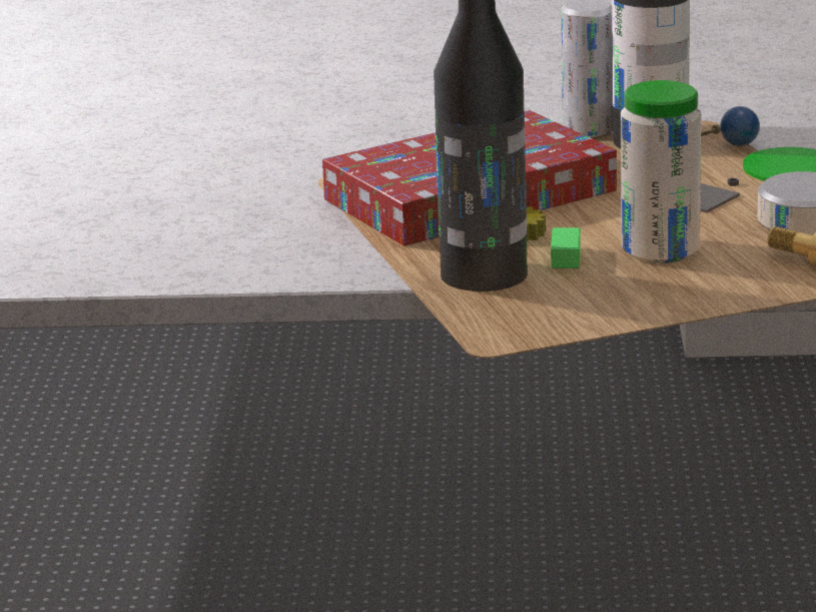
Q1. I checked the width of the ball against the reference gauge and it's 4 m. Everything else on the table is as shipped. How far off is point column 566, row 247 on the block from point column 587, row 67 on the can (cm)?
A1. 34 cm.

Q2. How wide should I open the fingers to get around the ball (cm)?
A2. About 4 cm, going by the photo. Is 4 m a typo?

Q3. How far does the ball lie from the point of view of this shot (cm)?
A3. 231 cm.

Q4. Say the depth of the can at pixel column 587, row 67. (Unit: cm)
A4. 233 cm.

